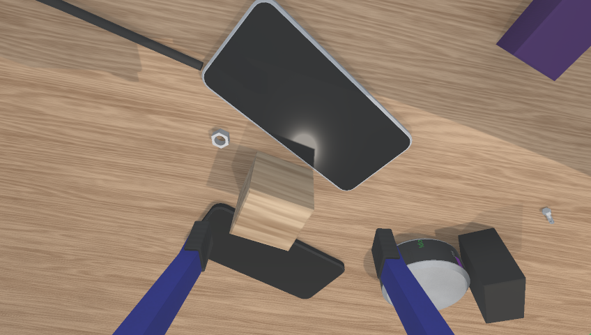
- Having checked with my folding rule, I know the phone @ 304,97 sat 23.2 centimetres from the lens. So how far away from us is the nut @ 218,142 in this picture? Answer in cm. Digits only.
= 26.2
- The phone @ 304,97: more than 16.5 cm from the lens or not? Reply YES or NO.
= YES
